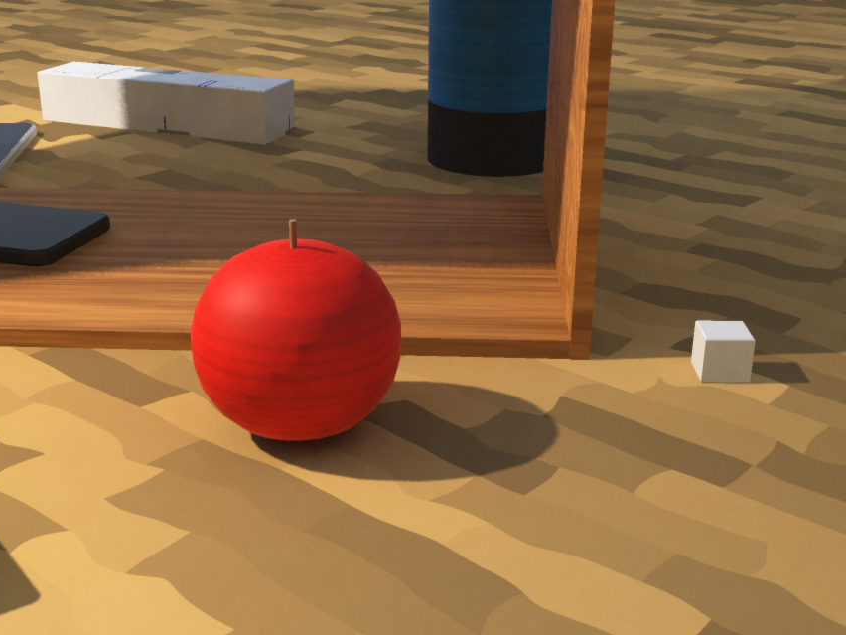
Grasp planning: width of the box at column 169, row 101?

4.8 centimetres

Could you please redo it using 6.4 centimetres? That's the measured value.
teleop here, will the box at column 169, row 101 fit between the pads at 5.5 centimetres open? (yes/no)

no

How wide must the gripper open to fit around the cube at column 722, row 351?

3.2 centimetres

